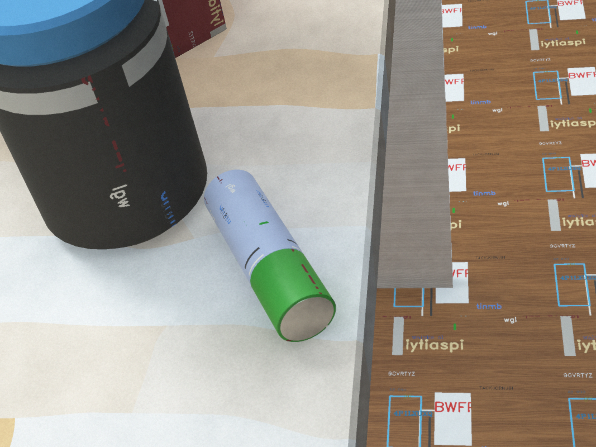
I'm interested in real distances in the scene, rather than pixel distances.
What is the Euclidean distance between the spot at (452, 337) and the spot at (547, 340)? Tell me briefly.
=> That's roughly 141 mm.
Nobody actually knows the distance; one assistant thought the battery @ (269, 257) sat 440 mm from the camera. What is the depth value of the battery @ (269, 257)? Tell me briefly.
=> Looks like 303 mm.
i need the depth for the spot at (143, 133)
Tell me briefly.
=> The depth is 310 mm.
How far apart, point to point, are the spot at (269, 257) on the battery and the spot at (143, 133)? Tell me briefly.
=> I get 60 mm.
